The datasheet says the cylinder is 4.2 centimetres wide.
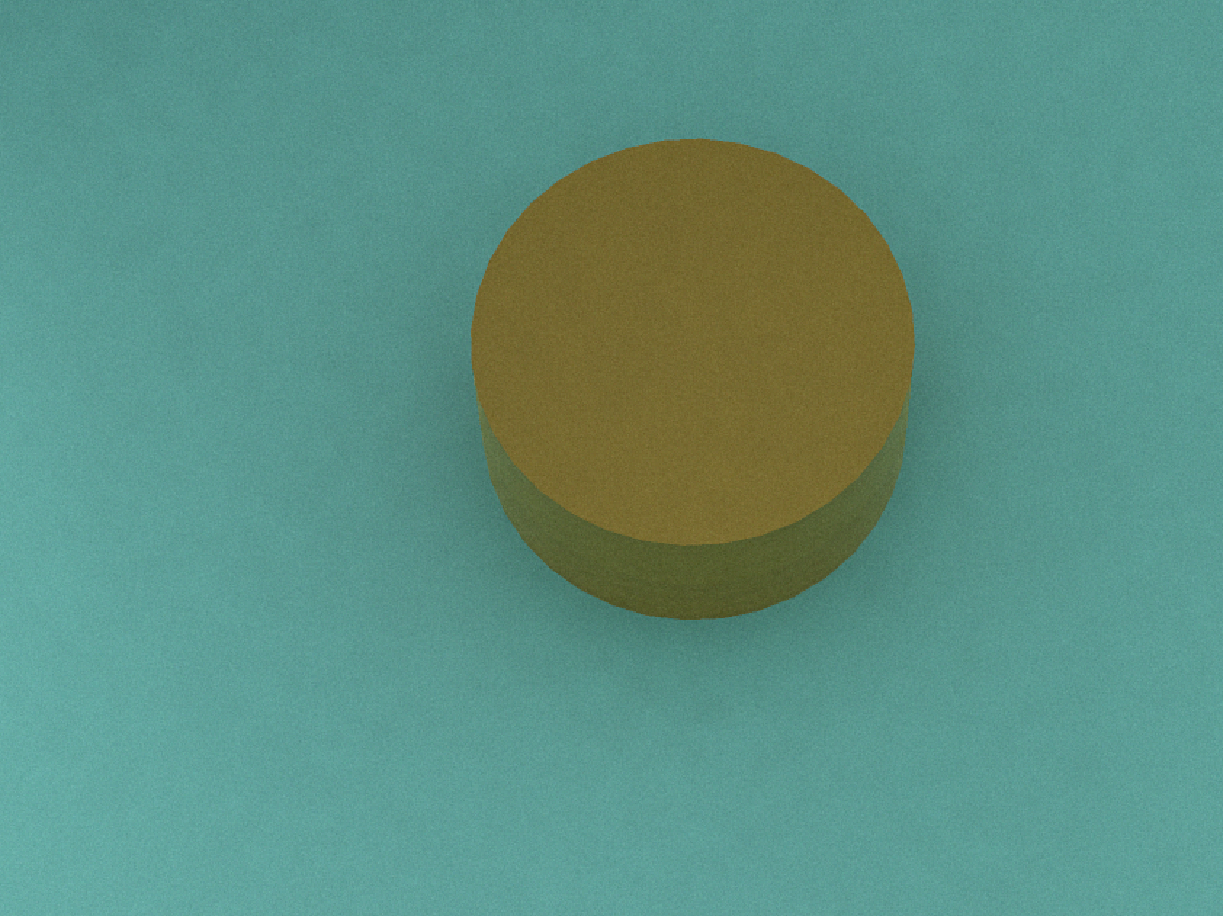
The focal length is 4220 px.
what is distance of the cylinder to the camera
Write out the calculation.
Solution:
Physical size = 4.2 cm (from the question)
Endpoints: (474, 379), (911, 379)
Apparent size = 911 - 474 = 437 px
Distance = focal length * physical size / apparent size = 4220 * 4.2 / 437 = 40.6 cm
